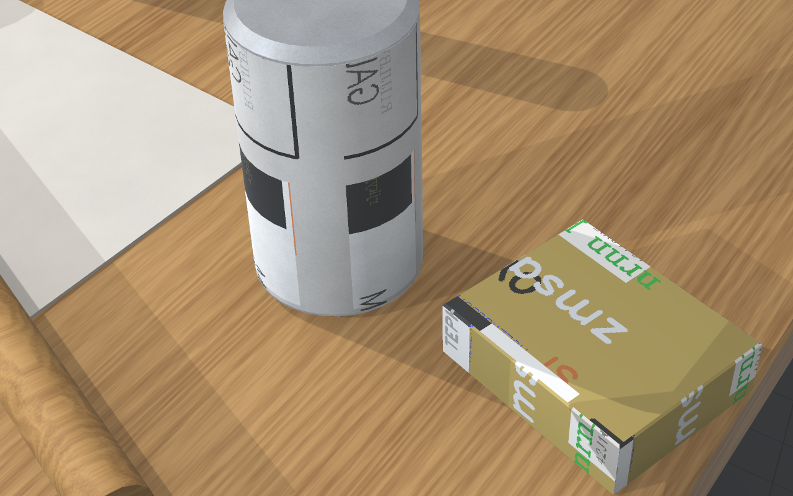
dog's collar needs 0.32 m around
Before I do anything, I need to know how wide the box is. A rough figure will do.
0.09 m
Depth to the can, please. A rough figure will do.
0.46 m
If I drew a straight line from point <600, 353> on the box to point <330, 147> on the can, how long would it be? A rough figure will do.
0.12 m
